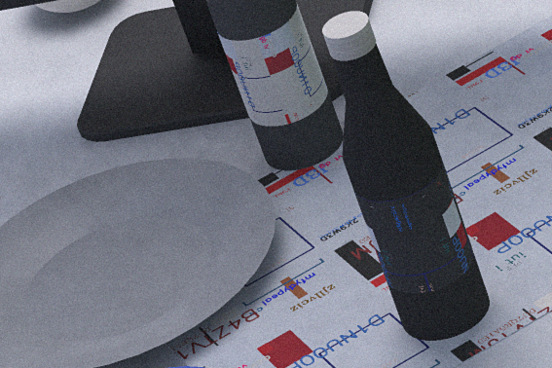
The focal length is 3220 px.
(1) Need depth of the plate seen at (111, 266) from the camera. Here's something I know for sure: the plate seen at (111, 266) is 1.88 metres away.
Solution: 1.88 metres
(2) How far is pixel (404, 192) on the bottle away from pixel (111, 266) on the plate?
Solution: 0.27 metres
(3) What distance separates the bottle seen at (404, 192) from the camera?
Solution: 1.68 metres
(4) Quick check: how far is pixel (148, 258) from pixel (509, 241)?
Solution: 0.22 metres
